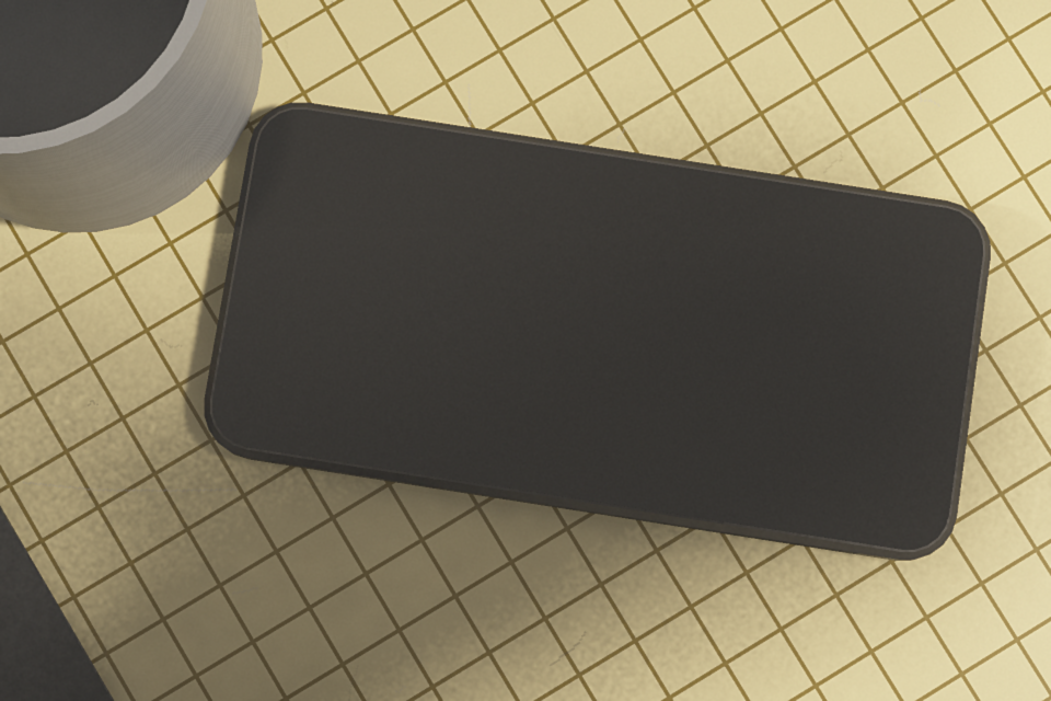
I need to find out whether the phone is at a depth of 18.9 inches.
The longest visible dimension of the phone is 6.2 inches.
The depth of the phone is 18.6 inches.
